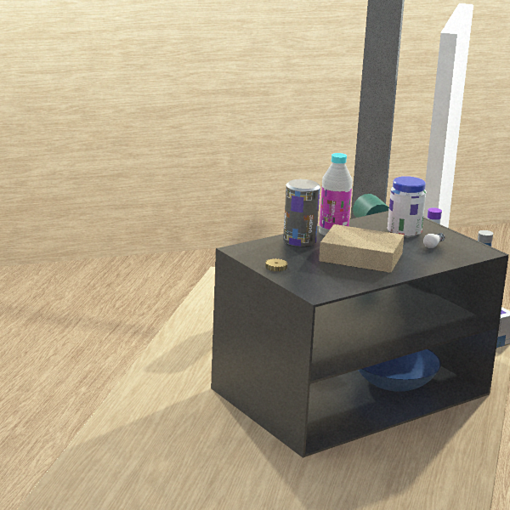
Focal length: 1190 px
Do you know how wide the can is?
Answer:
0.06 m
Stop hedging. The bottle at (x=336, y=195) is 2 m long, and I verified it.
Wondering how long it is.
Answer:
Roughly 0.14 m. The 2 m figure must have the wrong number or unit.
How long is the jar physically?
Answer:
0.12 m
